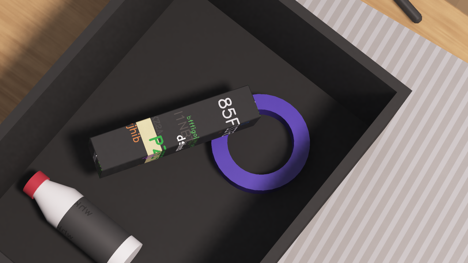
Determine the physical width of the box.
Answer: 0.05 metres
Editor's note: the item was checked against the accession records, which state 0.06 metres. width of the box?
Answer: 0.06 metres
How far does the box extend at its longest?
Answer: 0.24 metres
